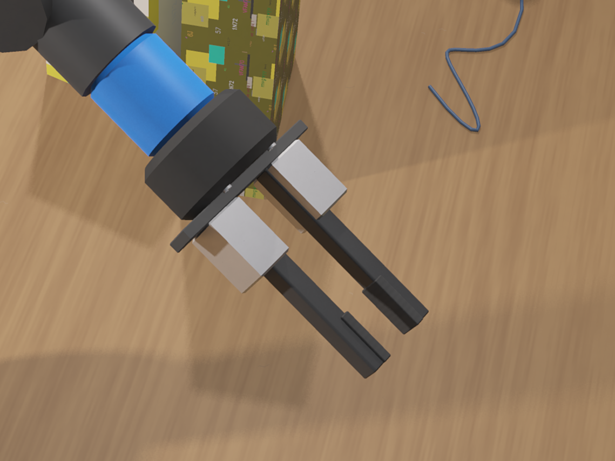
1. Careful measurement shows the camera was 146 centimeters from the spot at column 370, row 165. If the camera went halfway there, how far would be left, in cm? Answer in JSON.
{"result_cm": 73}
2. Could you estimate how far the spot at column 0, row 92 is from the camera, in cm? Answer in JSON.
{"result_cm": 148.2}
